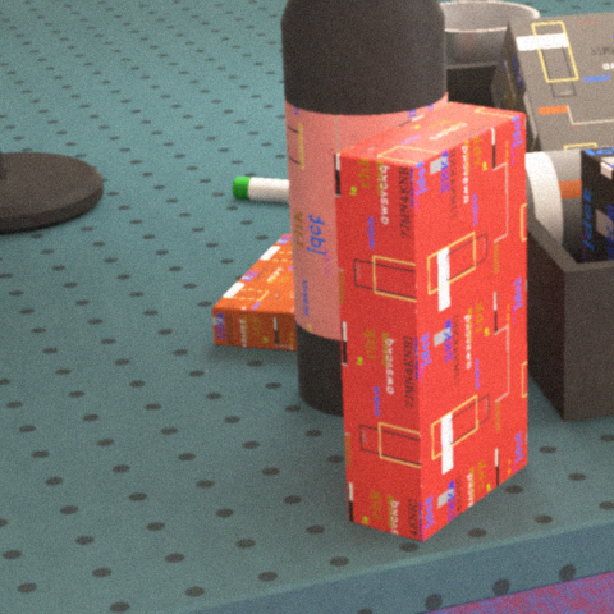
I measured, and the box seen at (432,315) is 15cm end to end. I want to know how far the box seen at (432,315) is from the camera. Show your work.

Actual size ≈ 15.0 cm (from the question)
Endpoints: (429, 112), (432, 534)
Apparent size = √((432 - 429)² + (534 - 112)²) = 422 px
Focal length ≈ 2020 px
Depth = focal length · actual size / apparent size = 2020 · 15.0 / 422 = 71.8 cm
